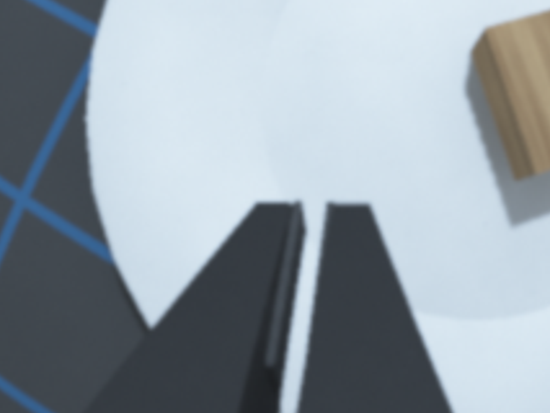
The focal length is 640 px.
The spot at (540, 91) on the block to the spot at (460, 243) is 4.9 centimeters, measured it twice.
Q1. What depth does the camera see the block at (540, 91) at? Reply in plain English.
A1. It's 15.2 centimeters away.

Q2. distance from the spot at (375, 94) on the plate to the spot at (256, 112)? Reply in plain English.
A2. Straight line: 3.5 centimeters.

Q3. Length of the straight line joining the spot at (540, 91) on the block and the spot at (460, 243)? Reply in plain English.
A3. Based on your figure, 4.9 centimeters.

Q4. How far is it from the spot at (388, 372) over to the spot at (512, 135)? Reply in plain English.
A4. I get 11.8 centimeters.

